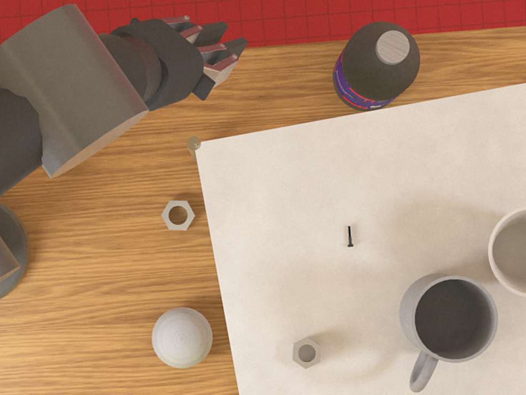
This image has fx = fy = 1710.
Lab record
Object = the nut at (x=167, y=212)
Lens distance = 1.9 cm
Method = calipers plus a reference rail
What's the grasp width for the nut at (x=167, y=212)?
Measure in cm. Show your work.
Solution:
1.9 cm can't be right, so I'll go by the picture.
Distance from the camera: about 186.2 cm
Opposite edges: (161, 214), (194, 216)
Size in the image = sqrt((194 - 161)^2 + (216 - 214)^2) = 33 px
True size = distance from the camera * size in the image / focal length = 186.2 * 33 / 1710 = 3.6 cm
